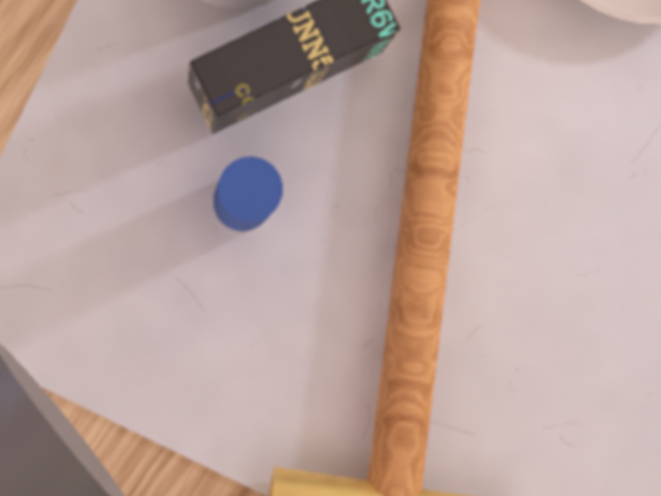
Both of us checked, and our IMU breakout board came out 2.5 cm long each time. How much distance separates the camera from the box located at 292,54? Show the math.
Actual size ≈ 9.4 cm
Edges: (197, 99), (389, 6)
Apparent size = √((389 - 197)² + (99 - 6)²) = 213 px
Focal length ≈ 1810 px
Depth = focal length × actual size / apparent size = 1810 × 9.4 / 213 = 79.9 cm
